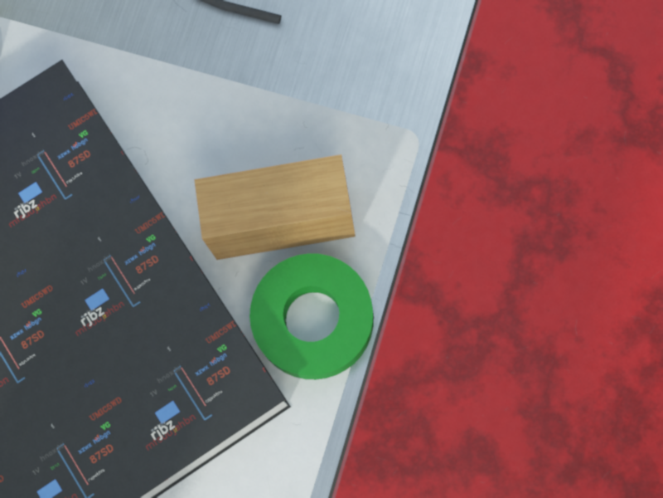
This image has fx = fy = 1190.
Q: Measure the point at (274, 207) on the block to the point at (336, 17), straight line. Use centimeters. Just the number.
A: 15
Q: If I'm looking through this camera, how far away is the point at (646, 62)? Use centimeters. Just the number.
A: 144.5
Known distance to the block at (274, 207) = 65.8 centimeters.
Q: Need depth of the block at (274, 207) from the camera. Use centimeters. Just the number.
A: 65.8
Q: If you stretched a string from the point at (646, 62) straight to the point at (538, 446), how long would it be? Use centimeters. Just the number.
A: 48.3
